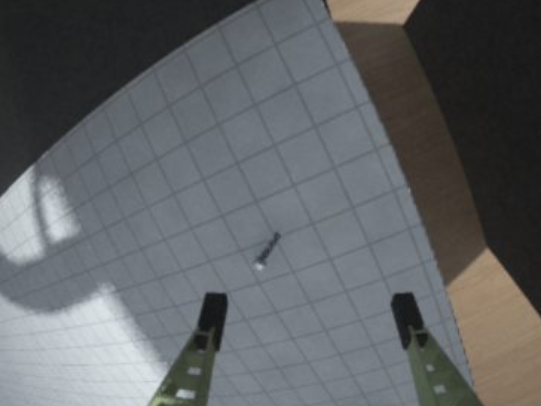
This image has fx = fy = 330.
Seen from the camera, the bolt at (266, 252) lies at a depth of 13.9 inches.
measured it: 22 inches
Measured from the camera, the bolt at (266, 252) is 22 inches away.
